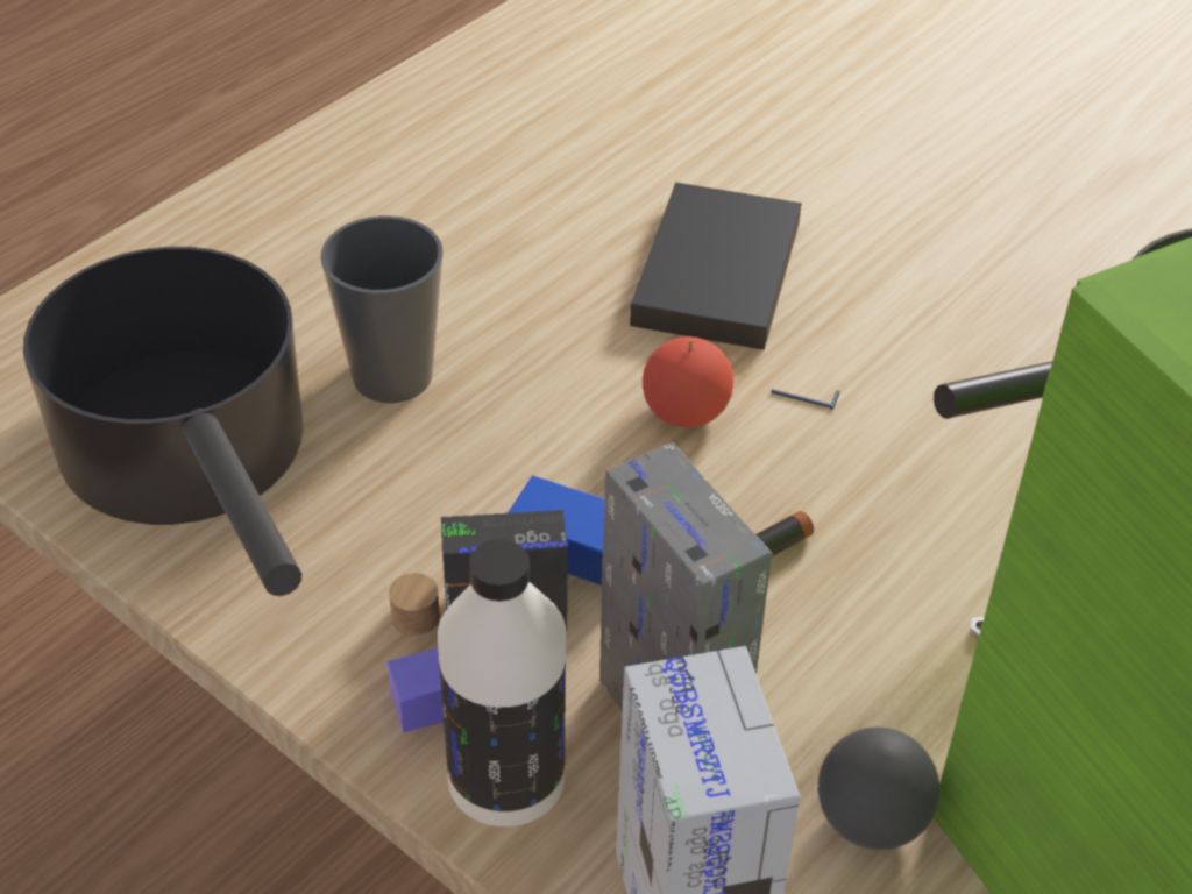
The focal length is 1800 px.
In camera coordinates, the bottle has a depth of 920 mm.
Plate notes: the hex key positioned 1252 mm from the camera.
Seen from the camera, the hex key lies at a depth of 1252 mm.
